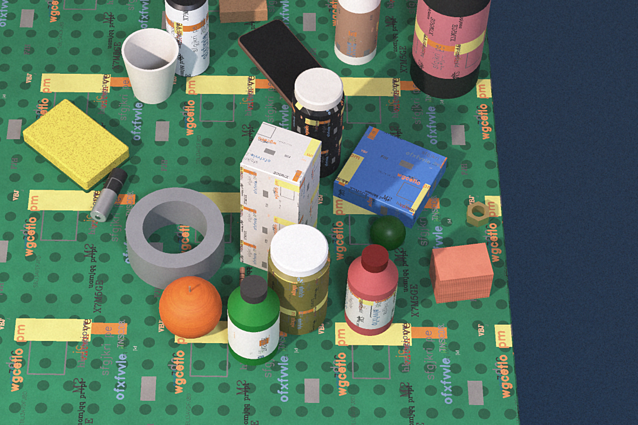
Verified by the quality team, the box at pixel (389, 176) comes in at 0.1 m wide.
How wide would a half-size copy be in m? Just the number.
0.05
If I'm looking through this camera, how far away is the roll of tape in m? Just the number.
1.96
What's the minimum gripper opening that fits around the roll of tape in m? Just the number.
0.1
